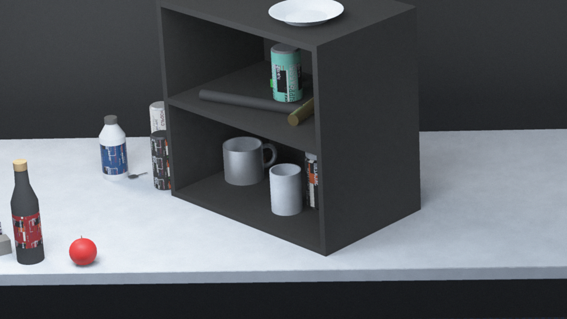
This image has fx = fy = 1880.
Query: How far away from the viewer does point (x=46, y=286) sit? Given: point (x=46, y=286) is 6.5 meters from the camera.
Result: 6.5 meters
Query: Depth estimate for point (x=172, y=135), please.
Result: about 5.5 meters
